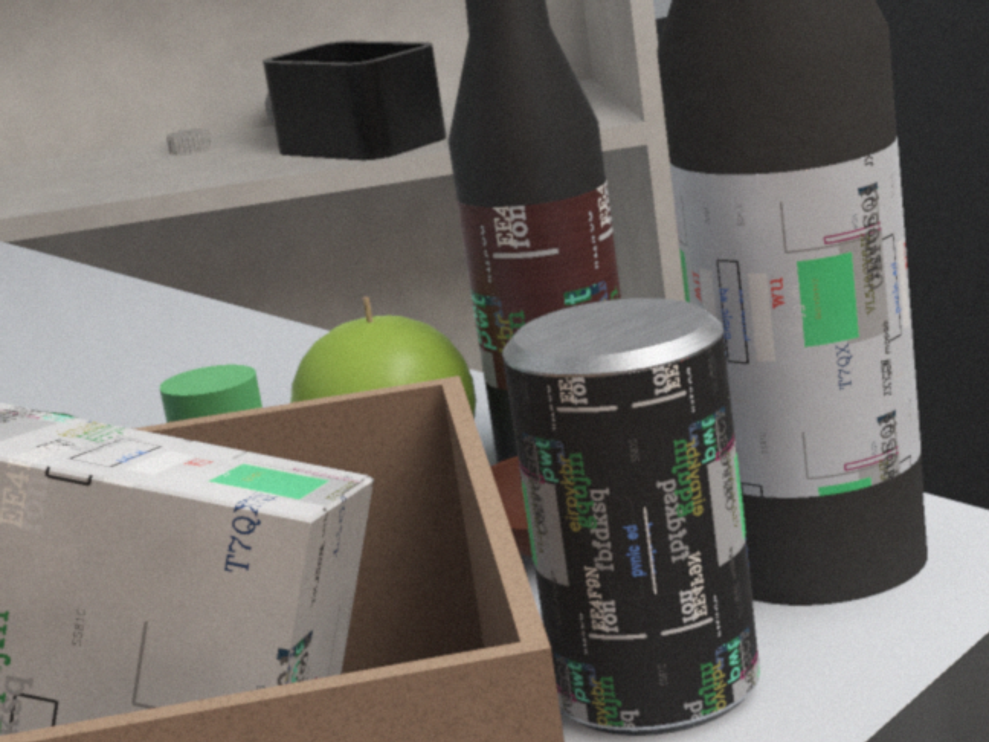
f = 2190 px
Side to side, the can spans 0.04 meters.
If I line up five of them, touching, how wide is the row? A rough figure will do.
0.2 meters
